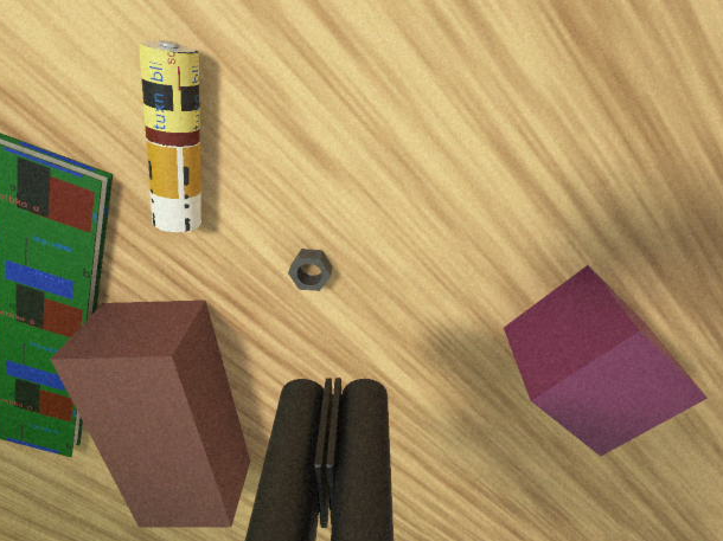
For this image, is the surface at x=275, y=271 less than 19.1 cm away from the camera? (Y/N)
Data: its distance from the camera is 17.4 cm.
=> Y
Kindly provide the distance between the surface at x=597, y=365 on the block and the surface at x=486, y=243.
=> 5.4 cm
